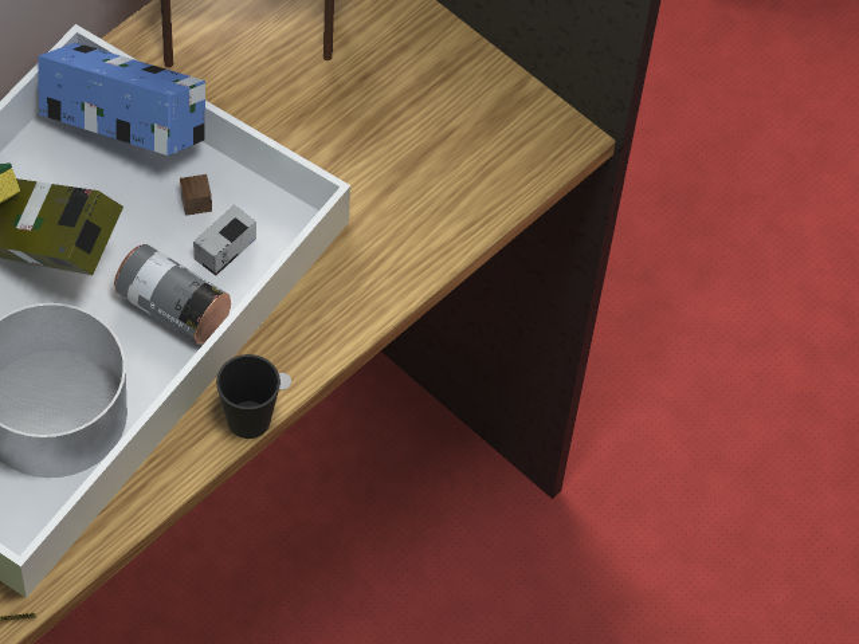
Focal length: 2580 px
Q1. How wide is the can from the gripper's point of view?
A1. 6 centimeters

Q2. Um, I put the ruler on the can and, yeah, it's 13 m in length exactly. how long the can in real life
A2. Roughly 13 centimeters. The 13 m figure must have the wrong number or unit.

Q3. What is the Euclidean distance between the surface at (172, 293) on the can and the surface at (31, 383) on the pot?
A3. 19 centimeters

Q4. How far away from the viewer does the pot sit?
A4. 288 centimeters

